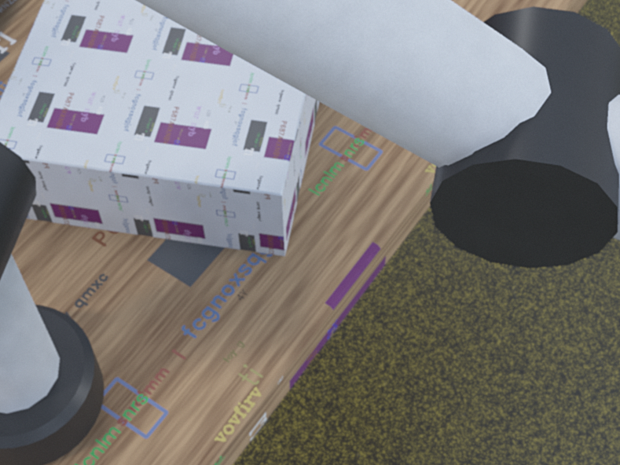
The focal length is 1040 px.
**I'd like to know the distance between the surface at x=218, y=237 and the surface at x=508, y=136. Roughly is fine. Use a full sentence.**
In the real scene, the surface at x=218, y=237 and the surface at x=508, y=136 are separated by 11 inches, point to point.

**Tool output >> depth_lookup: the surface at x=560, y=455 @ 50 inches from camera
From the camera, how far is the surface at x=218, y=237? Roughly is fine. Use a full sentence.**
The scene depth at the surface at x=218, y=237 is 22 inches.

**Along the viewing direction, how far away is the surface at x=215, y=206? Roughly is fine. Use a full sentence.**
The distance from the camera to the surface at x=215, y=206 is 21 inches.

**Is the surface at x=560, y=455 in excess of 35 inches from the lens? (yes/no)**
Yes

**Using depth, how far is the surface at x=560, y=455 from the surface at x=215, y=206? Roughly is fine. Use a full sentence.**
A straight line from the surface at x=560, y=455 to the surface at x=215, y=206 would be 34 inches long.

